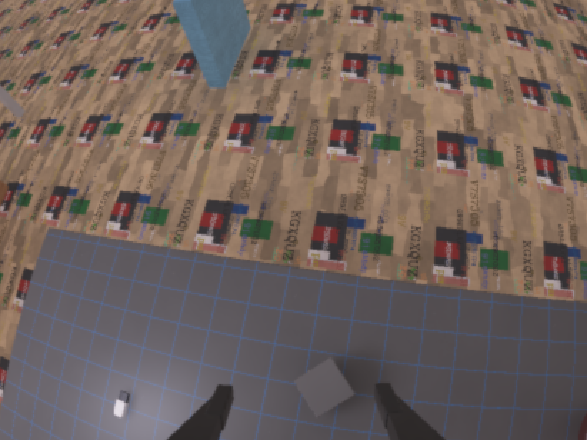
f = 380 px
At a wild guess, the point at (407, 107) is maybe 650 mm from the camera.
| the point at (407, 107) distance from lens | 1270 mm |
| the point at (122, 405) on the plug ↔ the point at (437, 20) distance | 1780 mm |
